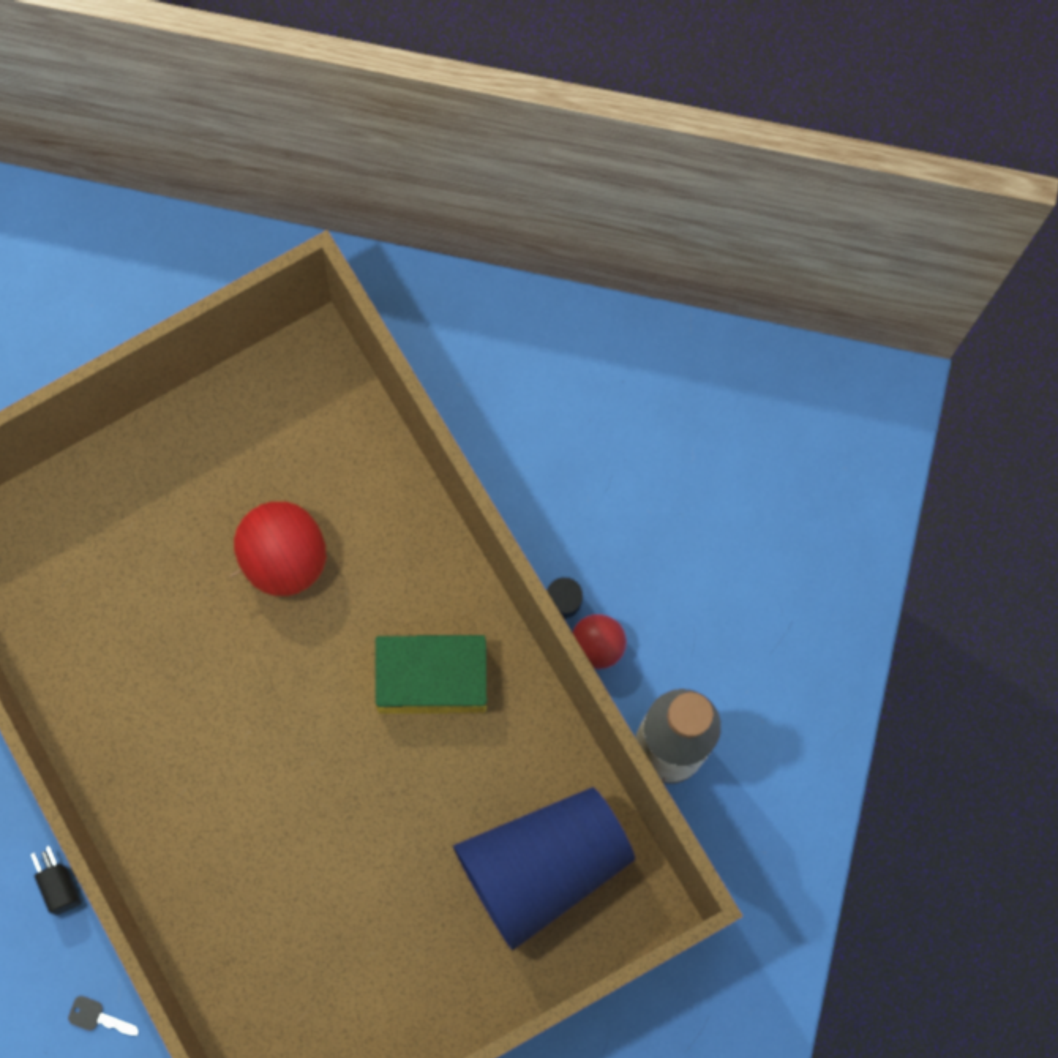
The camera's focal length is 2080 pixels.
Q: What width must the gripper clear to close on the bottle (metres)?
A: 0.05
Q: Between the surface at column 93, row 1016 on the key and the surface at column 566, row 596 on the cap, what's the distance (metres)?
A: 0.49
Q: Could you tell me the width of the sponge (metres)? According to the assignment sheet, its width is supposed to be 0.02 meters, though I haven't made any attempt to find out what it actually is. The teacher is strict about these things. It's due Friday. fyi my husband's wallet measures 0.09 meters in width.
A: 0.08
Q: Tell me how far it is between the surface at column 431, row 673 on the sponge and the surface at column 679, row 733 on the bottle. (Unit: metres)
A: 0.22
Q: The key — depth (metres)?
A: 1.6
